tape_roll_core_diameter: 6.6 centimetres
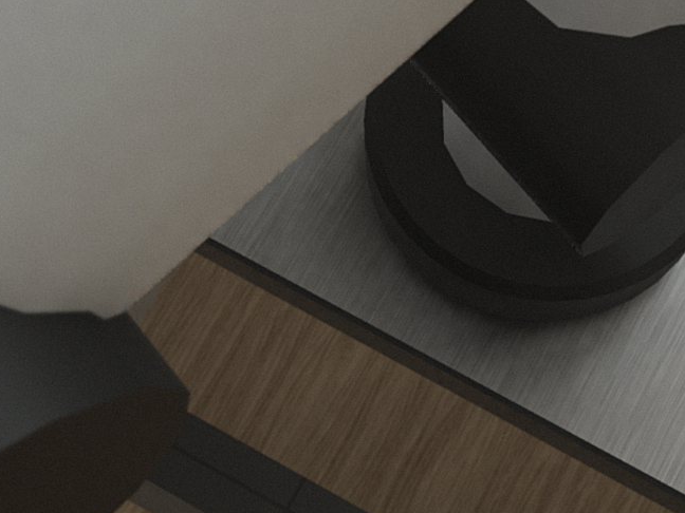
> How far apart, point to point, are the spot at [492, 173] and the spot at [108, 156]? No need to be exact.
Approximately 25 centimetres
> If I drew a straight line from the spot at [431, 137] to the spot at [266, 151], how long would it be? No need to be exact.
Approximately 26 centimetres
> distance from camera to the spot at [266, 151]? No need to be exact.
Approximately 20 centimetres
